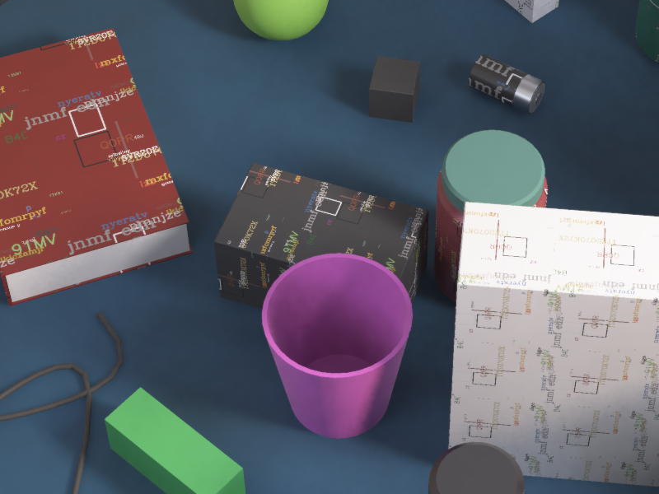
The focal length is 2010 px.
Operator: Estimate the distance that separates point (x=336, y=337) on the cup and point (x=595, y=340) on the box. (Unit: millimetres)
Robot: 225 mm
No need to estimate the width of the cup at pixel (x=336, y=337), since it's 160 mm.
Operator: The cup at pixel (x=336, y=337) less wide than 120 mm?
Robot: no
